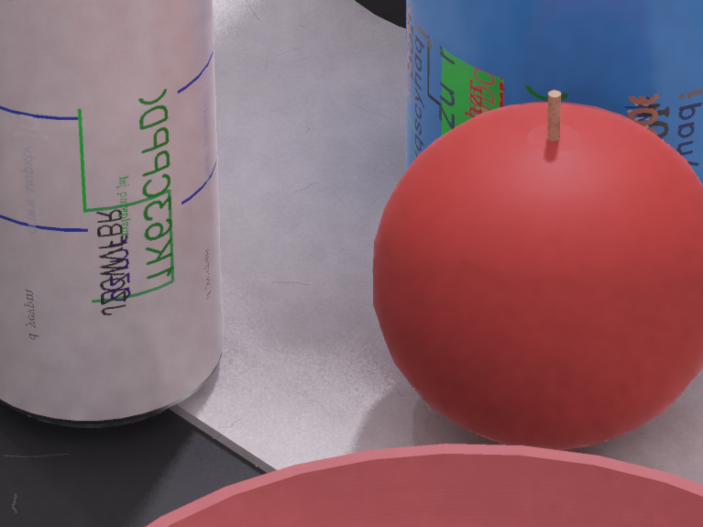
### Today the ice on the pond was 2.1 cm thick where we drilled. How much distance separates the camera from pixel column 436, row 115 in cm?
84.2

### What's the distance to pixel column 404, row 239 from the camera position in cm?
77.7

